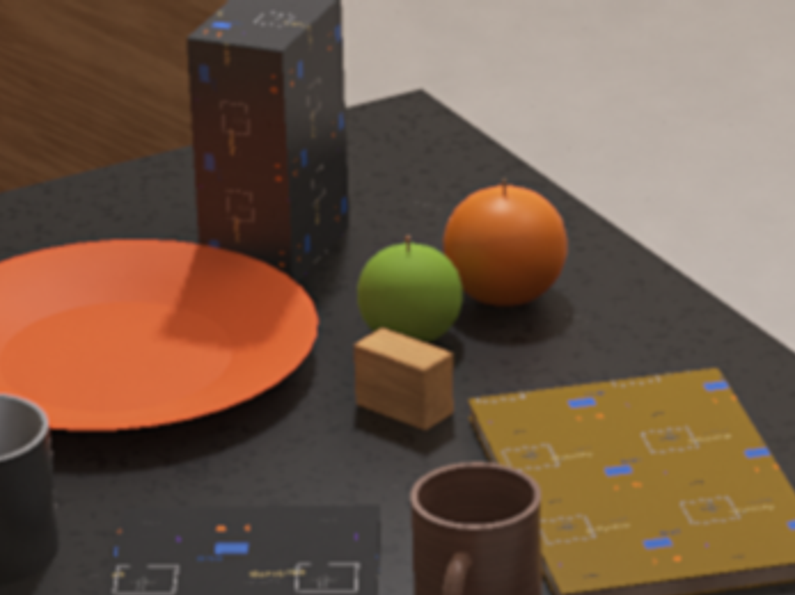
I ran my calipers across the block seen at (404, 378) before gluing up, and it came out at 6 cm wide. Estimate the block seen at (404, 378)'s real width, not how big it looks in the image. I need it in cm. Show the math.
Actual size ≈ 6.0 cm (as stated)
So the width is 6.0 cm.
